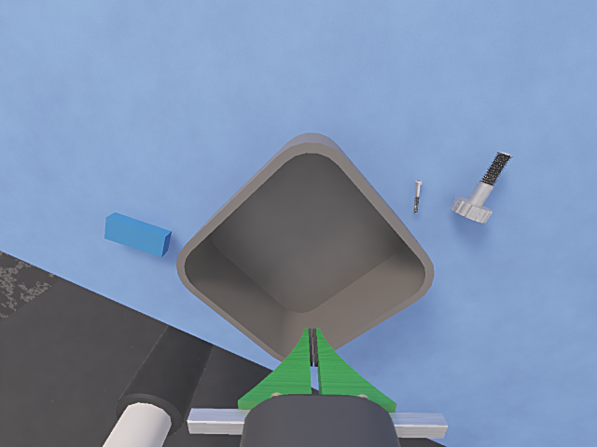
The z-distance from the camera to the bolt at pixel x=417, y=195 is 234 mm.
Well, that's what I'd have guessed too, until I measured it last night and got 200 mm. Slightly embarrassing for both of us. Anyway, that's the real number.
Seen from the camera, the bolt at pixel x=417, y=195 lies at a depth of 200 mm.
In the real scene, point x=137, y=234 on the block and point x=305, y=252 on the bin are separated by 136 mm, point to point.
